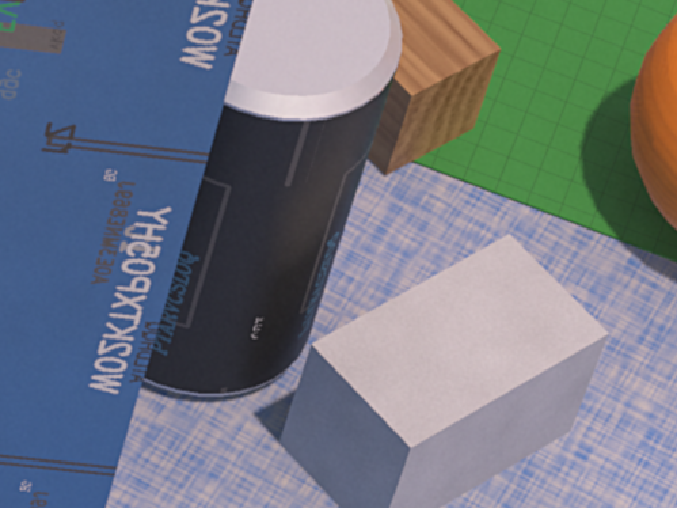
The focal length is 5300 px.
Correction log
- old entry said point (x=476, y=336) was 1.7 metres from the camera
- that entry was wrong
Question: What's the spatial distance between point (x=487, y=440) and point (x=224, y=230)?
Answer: Approximately 0.1 metres.

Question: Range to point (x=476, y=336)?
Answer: Approximately 1.41 metres.

